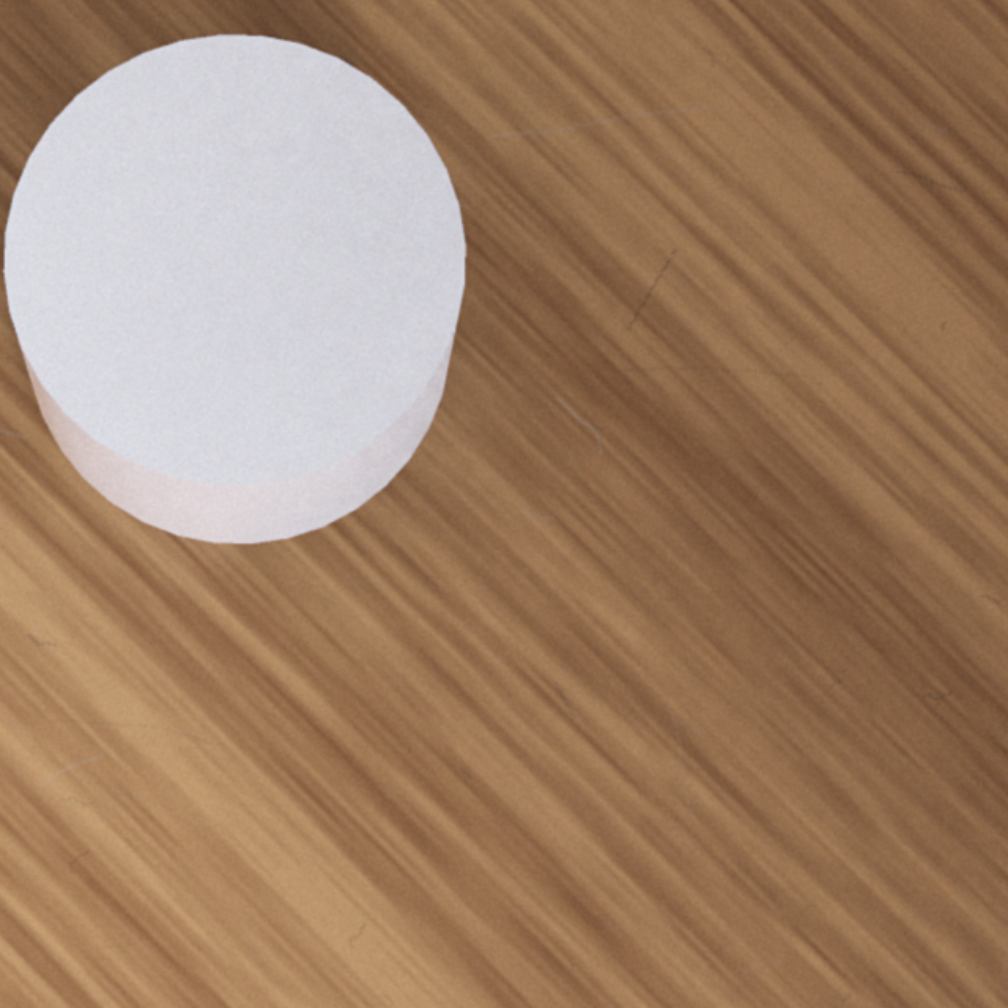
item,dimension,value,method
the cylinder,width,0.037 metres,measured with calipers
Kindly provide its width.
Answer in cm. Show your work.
Actual size = 3.7 cm (from the question)
So the width is 3.7 cm.
